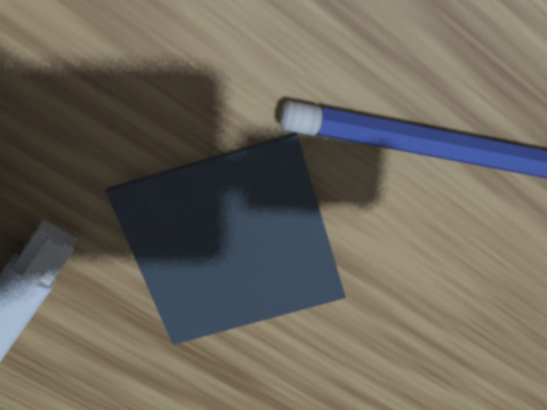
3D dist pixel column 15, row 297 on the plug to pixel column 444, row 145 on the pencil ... 12.9 centimetres
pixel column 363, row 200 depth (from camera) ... 23.7 centimetres
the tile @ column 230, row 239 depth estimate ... 23.7 centimetres
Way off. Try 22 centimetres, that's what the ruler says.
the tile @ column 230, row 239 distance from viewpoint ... 22 centimetres
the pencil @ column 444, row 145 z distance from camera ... 20.6 centimetres
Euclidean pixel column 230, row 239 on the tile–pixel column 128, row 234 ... 2.8 centimetres
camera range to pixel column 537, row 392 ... 25.4 centimetres
